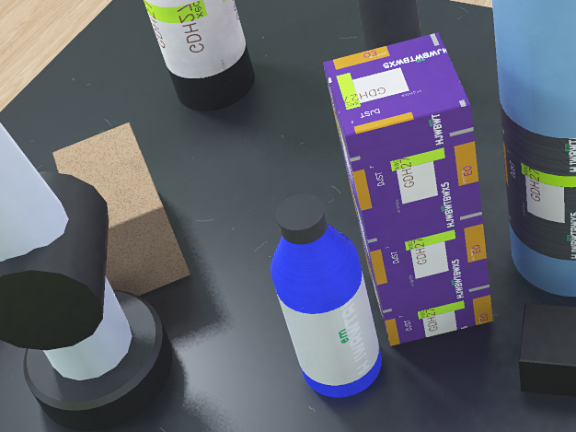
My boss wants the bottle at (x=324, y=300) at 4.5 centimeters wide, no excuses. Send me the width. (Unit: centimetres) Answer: about 5.4 centimeters
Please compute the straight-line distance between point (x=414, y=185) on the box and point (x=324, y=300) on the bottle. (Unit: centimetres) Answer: about 9 centimeters
